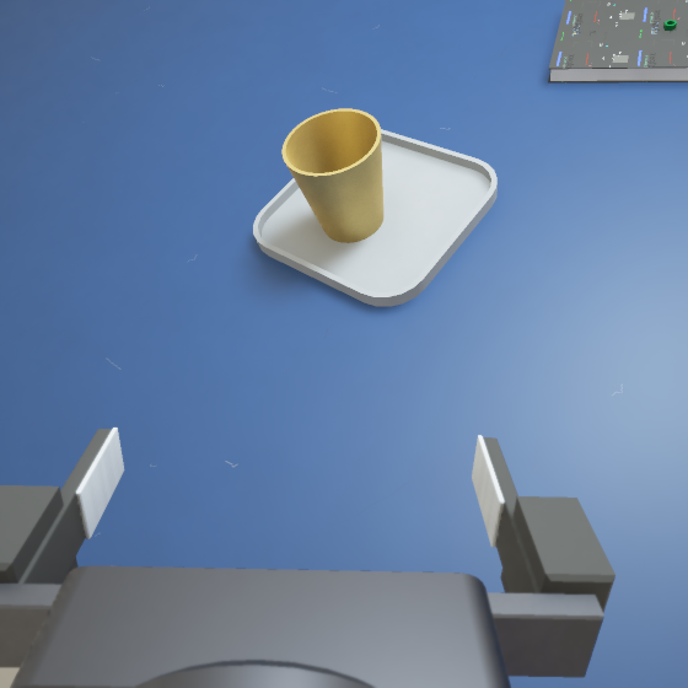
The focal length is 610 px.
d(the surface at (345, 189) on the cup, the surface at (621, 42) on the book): 332 millimeters
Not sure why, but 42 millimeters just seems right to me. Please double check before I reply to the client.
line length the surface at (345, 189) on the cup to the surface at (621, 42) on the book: 332 millimeters
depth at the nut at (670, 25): 576 millimeters
